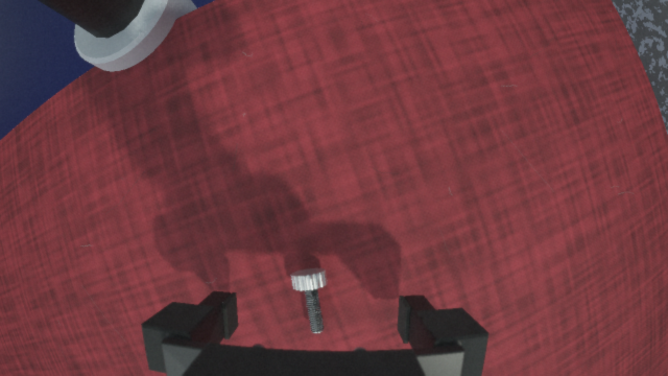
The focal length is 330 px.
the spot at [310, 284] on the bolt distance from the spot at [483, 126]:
137 mm
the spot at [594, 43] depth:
188 mm
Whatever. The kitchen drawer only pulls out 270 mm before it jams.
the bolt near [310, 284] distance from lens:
169 mm
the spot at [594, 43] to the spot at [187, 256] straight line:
332 mm
